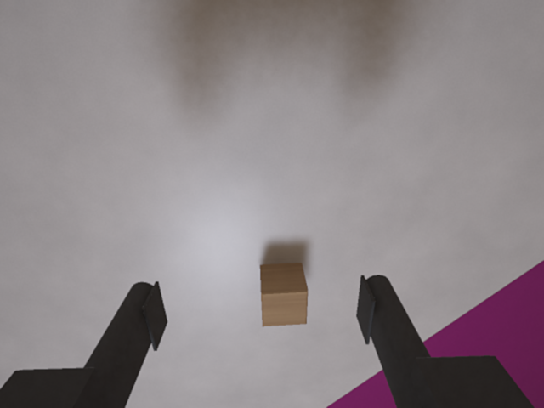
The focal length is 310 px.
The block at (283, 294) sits 20.5 cm from the camera.
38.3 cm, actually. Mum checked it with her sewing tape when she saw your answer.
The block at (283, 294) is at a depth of 38.3 cm.
